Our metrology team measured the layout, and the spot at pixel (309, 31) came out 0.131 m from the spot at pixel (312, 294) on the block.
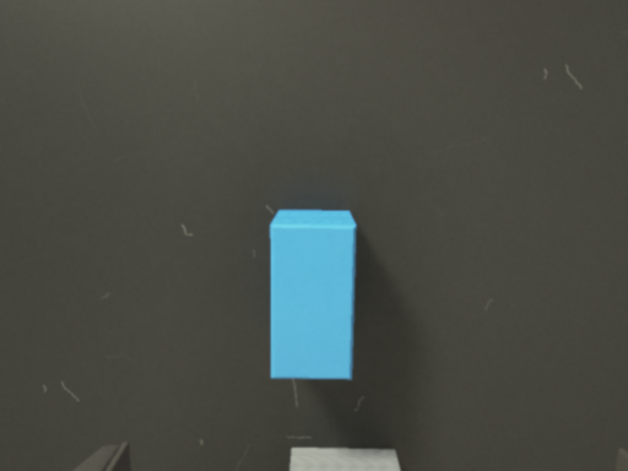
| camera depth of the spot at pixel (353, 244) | 0.214 m |
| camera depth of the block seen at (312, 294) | 0.218 m |
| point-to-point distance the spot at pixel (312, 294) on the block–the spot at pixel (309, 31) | 0.131 m |
